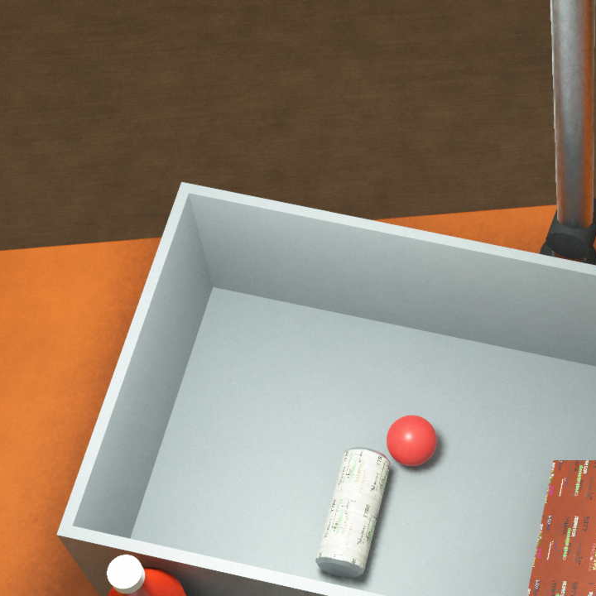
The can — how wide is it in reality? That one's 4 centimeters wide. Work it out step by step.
Real span ~ 4.0 cm (your figure)
No estimate is needed, so the answer is 4.0 cm.
